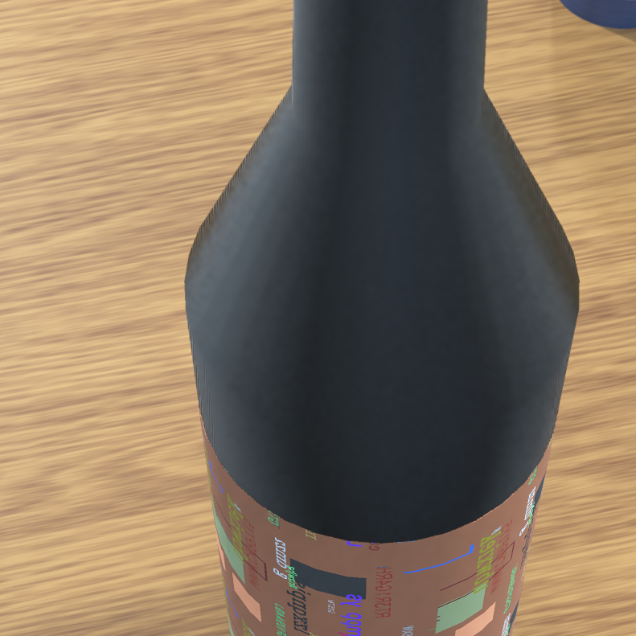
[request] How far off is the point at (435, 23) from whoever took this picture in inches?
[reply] 9.4
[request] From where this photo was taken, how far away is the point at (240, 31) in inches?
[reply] 24.1
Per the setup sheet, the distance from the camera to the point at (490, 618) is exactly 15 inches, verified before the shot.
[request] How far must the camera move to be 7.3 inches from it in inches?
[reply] 7.7
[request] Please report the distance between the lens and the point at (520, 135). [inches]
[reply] 23.1
